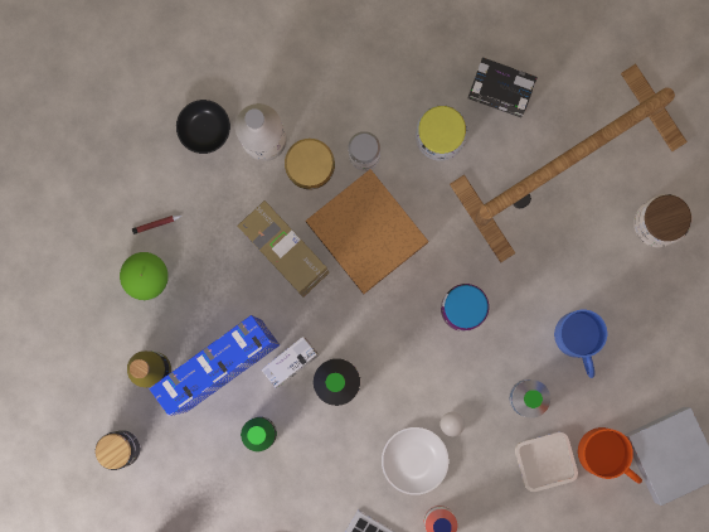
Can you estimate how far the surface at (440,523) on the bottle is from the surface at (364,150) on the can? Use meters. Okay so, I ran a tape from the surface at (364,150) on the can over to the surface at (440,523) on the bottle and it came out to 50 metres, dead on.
That 50 metres doesn't fit this picture. I'd estimate 0.62 metres.
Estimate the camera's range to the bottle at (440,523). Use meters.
3.47 metres or so.
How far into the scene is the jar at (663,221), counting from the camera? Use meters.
Roughly 3.51 metres from the viewpoint.
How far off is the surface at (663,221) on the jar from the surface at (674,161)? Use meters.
roughly 0.18 metres
